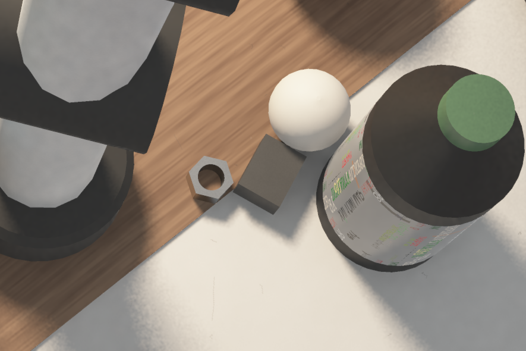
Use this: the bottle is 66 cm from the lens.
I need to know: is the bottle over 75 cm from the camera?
Nope

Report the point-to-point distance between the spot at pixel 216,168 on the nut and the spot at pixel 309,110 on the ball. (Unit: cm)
4.1 cm

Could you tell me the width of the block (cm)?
1.7 cm

